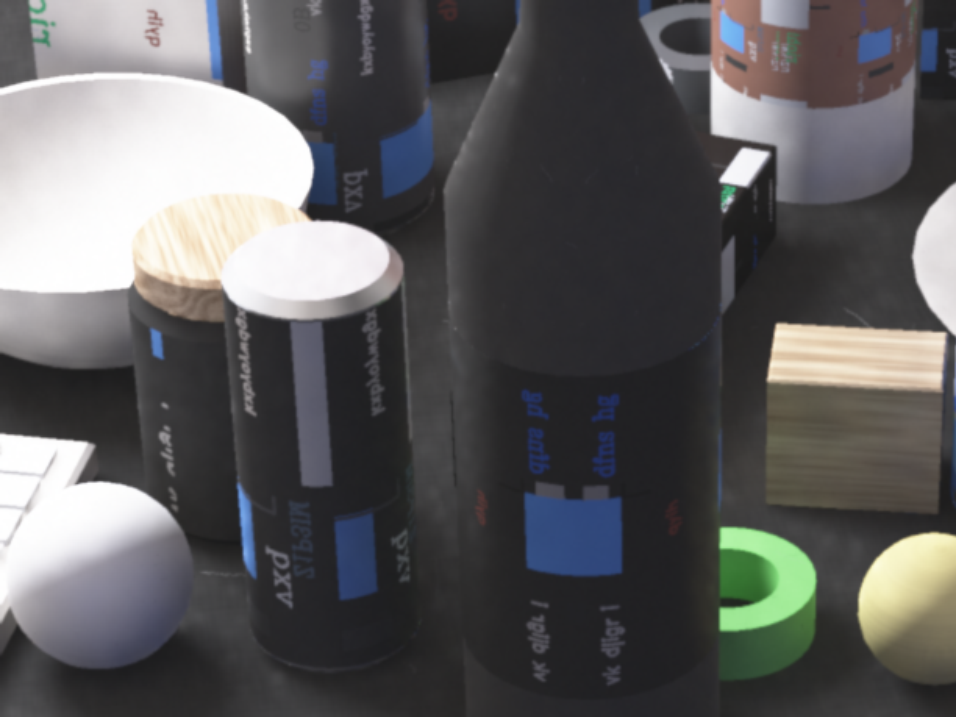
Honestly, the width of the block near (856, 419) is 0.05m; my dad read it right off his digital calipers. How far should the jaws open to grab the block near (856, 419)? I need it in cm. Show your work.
Physical span = 5.0 cm (your figure)
Answer: 5.0 cm
